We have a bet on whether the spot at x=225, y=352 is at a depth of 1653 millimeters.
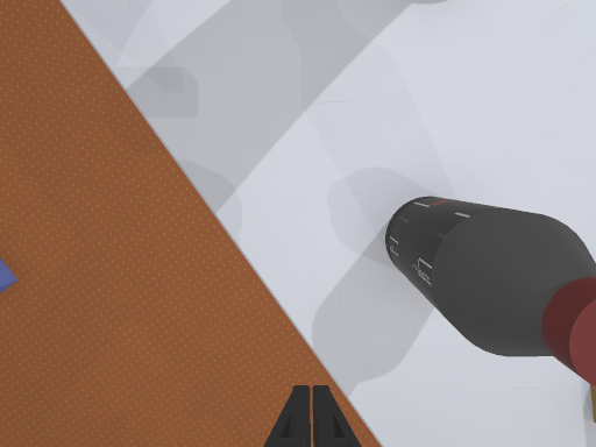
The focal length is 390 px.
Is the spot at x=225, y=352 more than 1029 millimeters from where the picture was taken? Yes.
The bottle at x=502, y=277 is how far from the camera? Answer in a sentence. I'd estimate 140 millimeters.
